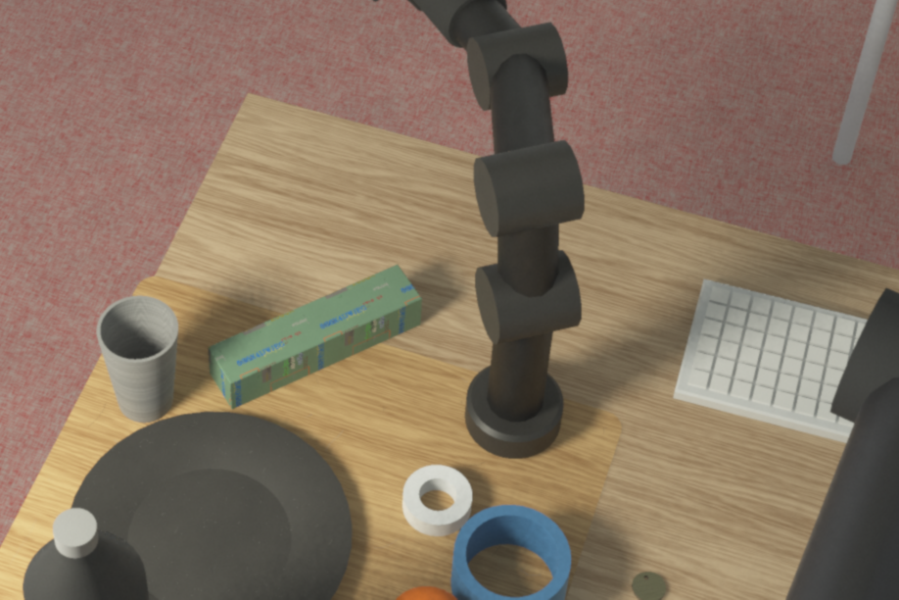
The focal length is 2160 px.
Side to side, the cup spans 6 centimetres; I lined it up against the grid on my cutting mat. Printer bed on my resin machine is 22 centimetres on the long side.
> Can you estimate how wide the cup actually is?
6 centimetres
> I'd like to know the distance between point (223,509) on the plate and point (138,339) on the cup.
approximately 17 centimetres
